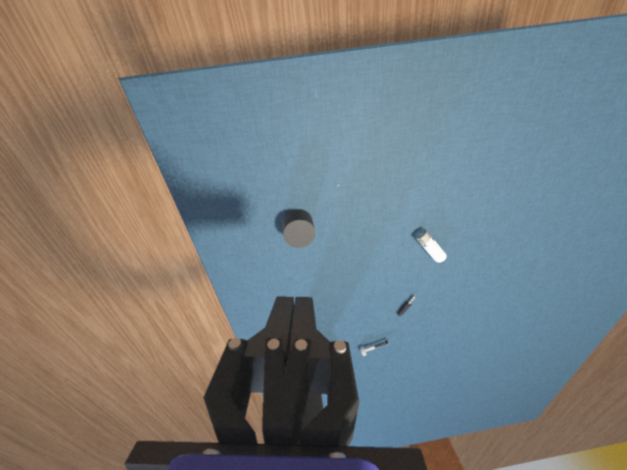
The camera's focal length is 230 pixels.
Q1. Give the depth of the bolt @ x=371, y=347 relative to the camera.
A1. 36 cm.

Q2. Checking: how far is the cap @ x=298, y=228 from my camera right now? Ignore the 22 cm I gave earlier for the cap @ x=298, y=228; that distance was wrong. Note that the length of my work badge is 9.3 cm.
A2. 22.1 cm.

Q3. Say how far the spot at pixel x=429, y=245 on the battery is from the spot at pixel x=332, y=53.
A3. 21 cm.

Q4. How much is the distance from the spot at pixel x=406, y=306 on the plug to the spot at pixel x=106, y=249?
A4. 114.4 cm.

